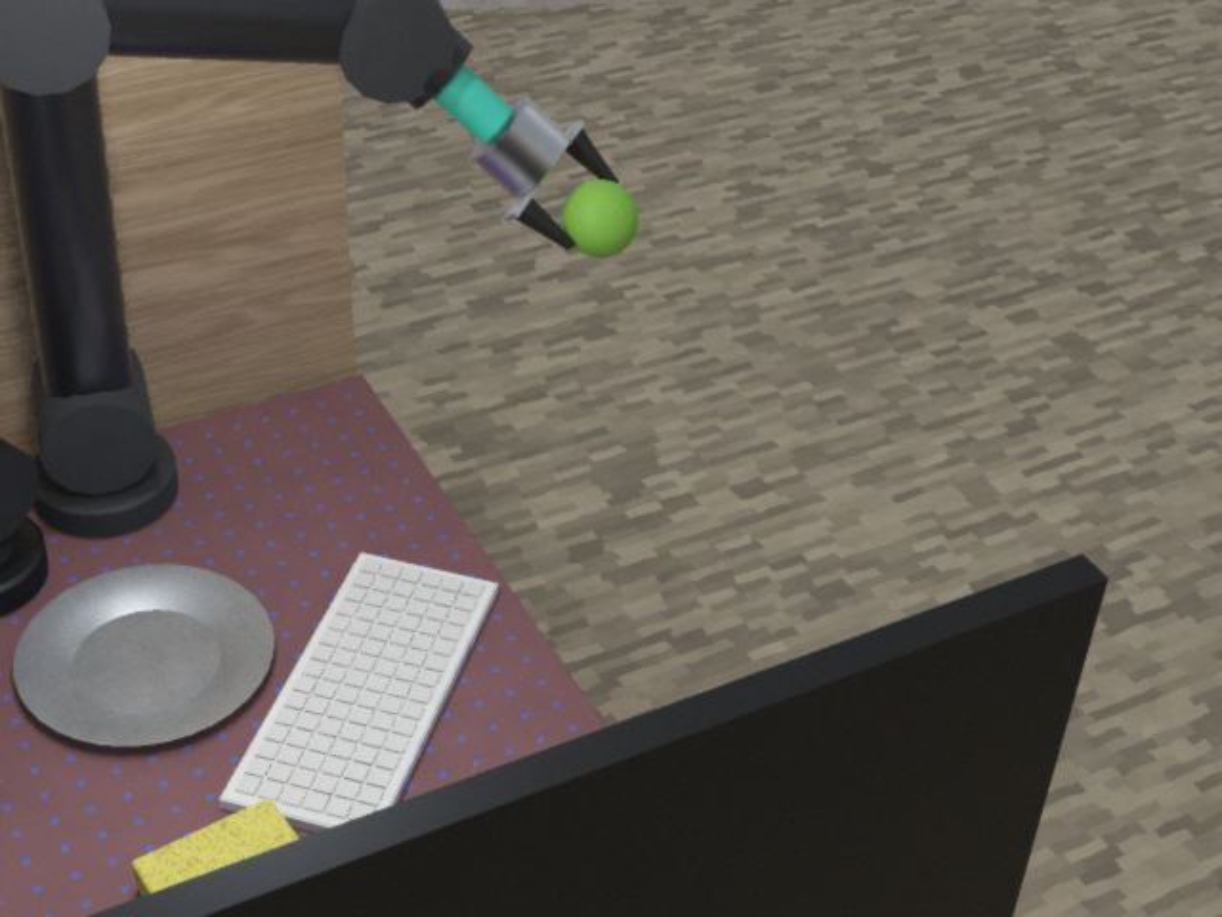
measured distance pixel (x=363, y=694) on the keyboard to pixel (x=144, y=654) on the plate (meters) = 0.2
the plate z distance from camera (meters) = 1.62
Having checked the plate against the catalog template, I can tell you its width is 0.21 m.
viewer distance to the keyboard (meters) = 1.57
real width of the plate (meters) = 0.21
